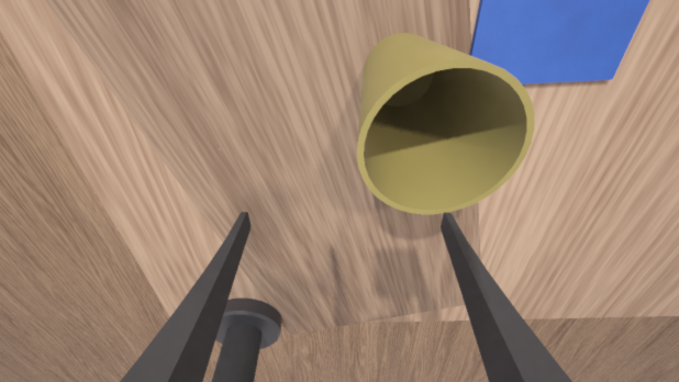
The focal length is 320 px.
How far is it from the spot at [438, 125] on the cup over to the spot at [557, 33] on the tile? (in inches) Roughly 4 inches in a straight line.
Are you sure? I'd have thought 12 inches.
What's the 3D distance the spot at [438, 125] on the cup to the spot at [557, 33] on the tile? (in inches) roughly 4 inches
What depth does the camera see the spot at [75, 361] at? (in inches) Looks like 67 inches.
